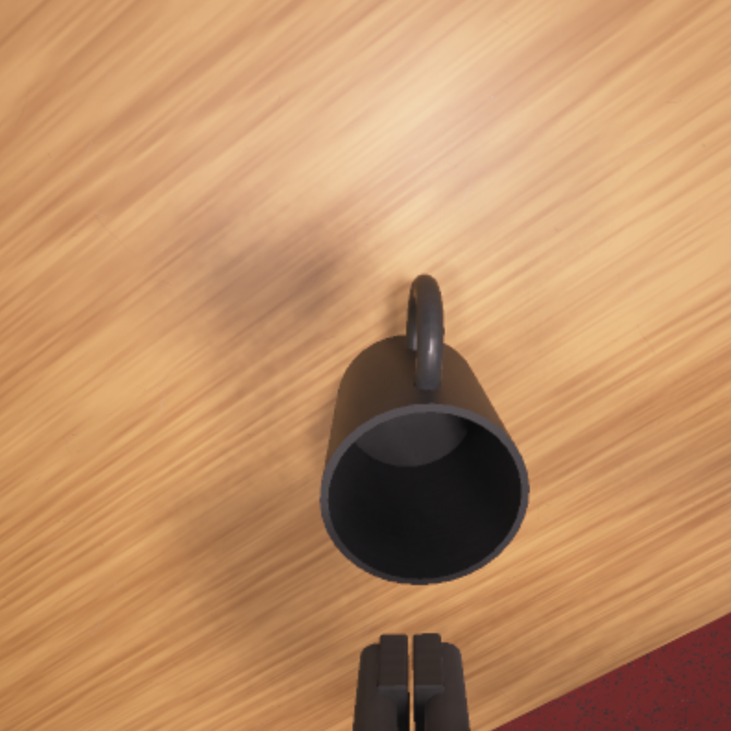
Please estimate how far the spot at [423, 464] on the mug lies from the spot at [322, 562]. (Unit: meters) 0.092 m
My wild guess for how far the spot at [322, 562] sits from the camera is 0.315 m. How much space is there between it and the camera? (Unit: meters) 0.311 m
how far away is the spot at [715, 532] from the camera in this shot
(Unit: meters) 0.302 m
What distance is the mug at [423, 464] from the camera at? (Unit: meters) 0.286 m
